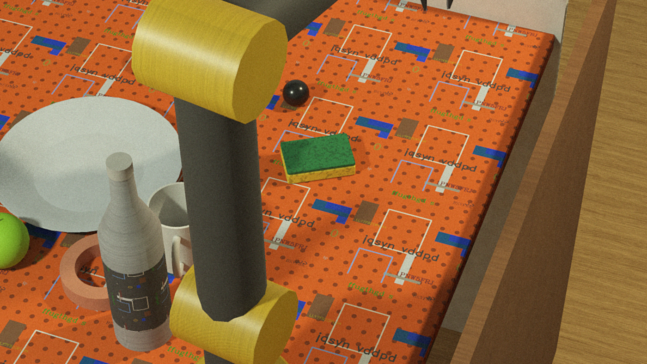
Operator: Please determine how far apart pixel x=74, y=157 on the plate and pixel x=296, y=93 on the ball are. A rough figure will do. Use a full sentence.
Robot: The direct distance between pixel x=74, y=157 on the plate and pixel x=296, y=93 on the ball works out to 0.3m.
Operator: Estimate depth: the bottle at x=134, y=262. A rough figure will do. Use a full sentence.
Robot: The distance from the camera to the bottle at x=134, y=262 is 1.7m.
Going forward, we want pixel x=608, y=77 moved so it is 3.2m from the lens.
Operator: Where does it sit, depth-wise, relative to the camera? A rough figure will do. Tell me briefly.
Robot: Measured from the camera, pixel x=608, y=77 is 3.4m away.
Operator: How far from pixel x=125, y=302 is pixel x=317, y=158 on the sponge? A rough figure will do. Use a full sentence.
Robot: Taking depth into account, pixel x=317, y=158 on the sponge and pixel x=125, y=302 are 0.4m apart.
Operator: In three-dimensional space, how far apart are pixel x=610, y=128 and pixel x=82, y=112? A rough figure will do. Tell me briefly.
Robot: Measured in 3D, the distance from pixel x=610, y=128 to pixel x=82, y=112 is 1.5m.
